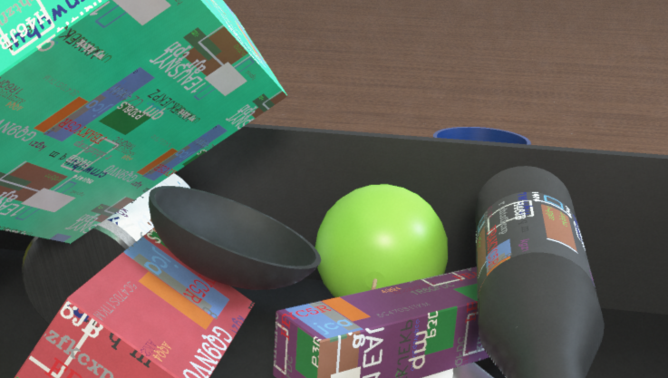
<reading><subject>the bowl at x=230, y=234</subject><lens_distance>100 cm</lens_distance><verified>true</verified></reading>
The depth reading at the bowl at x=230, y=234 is 100 cm.
